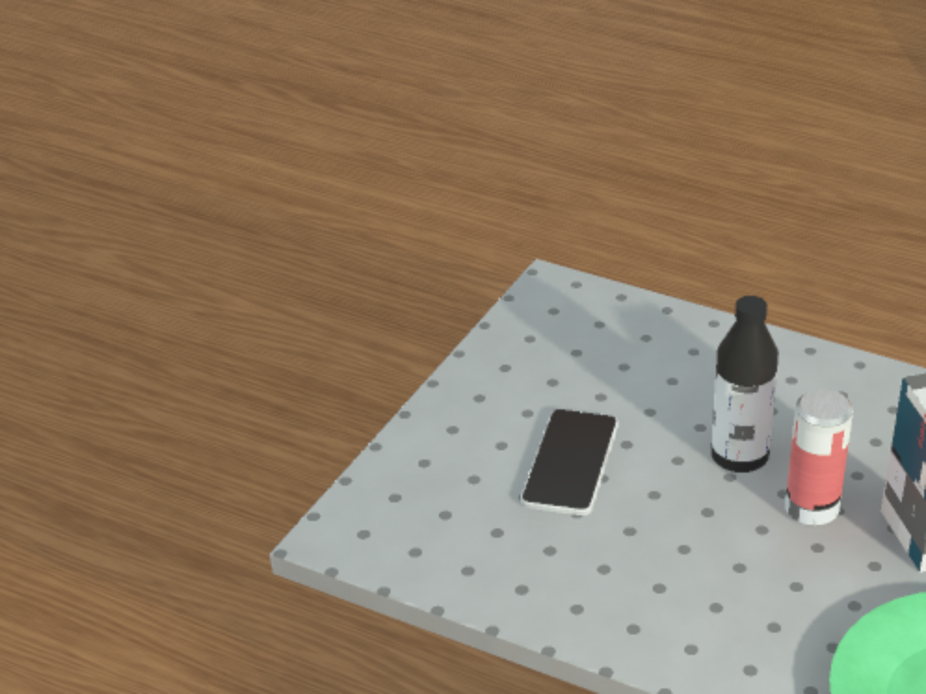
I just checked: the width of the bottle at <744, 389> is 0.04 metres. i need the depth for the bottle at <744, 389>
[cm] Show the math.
Physical size ≈ 4.0 cm (given)
Endpoints: (717, 382), (774, 386)
Apparent size = sqrt((774 - 717)^2 + (386 - 382)^2) = 57 px
Focal length ≈ 1590 px
Depth = focal length * physical size / apparent size = 1590 * 4.0 / 57 = 111.6 cm
